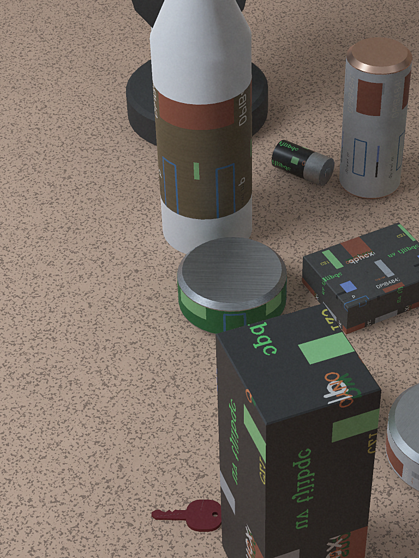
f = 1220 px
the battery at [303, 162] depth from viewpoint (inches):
41.7
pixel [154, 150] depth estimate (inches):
43.9
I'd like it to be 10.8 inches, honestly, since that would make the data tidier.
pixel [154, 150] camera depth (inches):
43.9
